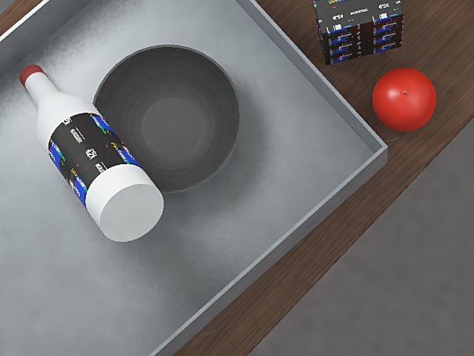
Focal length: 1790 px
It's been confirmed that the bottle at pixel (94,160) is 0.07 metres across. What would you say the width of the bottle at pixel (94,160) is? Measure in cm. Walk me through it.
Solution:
Real size = 7.0 cm (as stated)
There's nothing to calculate: the width is 7.0 cm.
